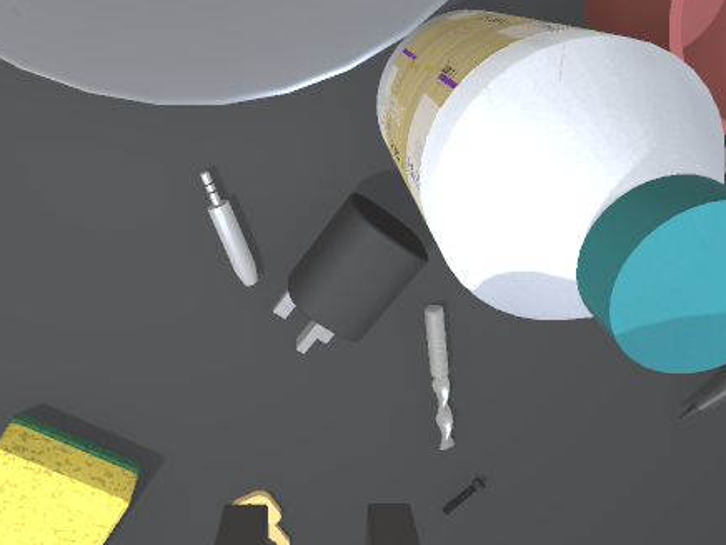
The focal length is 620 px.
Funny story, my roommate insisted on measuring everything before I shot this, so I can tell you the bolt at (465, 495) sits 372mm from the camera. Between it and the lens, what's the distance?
372mm
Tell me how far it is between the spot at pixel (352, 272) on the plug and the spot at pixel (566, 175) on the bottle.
around 142mm
